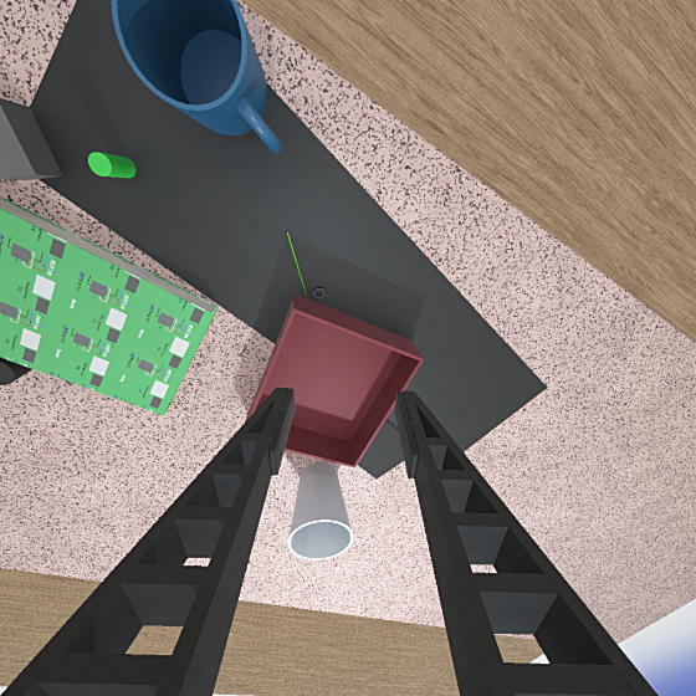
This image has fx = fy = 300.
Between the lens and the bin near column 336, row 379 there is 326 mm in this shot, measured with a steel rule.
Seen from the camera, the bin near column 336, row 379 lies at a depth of 326 mm.
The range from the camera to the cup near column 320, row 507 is 319 mm.
